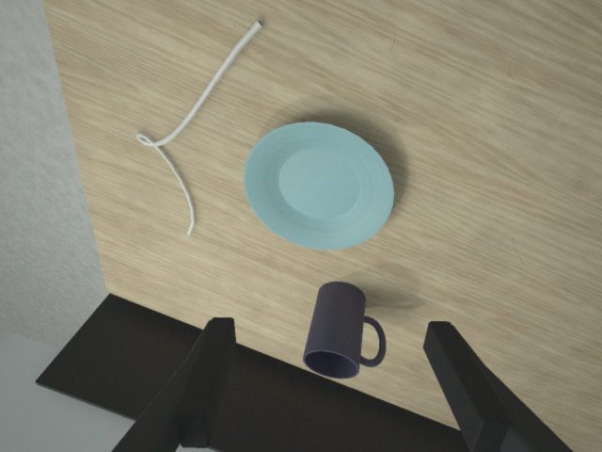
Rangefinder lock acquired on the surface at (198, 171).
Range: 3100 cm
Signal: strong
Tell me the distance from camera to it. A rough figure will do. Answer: About 38 cm, going by the photo. Is 3100 cm a typo?
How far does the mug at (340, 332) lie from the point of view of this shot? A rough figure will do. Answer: 40 cm
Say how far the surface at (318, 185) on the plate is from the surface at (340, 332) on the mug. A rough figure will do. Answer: 19 cm
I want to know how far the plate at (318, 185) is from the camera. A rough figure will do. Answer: 35 cm
